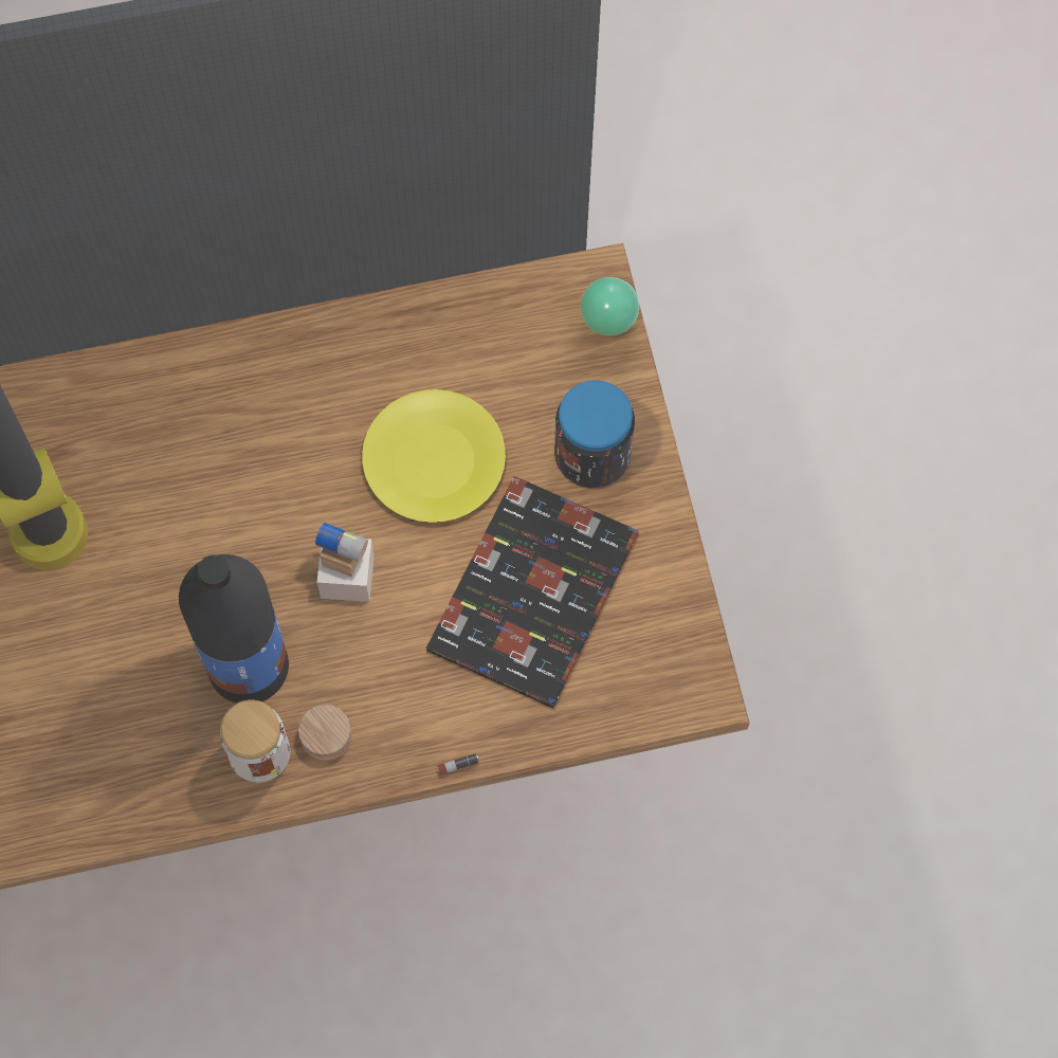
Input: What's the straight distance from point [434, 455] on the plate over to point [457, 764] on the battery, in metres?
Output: About 0.36 metres apart.
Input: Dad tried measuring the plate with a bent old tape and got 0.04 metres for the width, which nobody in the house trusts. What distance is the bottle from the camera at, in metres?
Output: Approximately 2.3 metres.
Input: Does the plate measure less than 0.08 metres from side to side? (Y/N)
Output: N.
